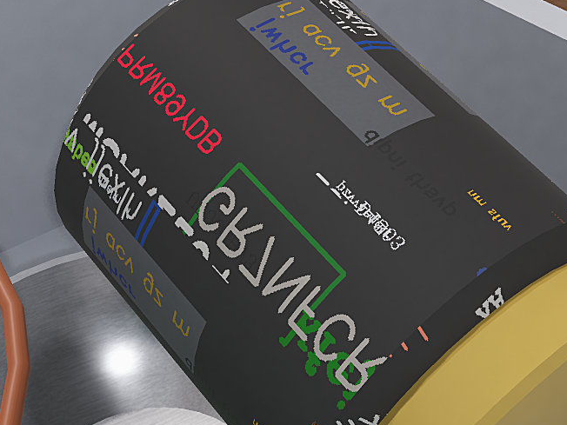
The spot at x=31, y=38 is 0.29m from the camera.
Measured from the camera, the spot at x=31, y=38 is 0.29m away.
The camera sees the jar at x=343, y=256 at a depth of 0.16m.
